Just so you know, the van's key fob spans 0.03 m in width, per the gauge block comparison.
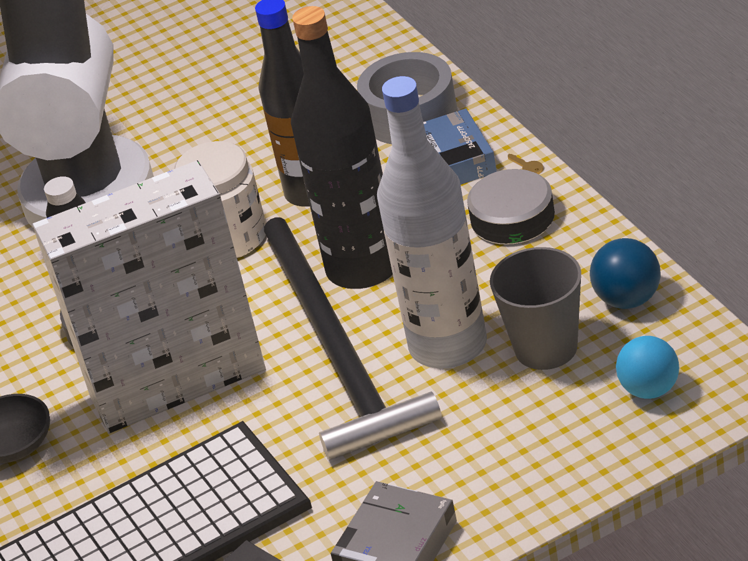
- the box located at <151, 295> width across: 0.17 m
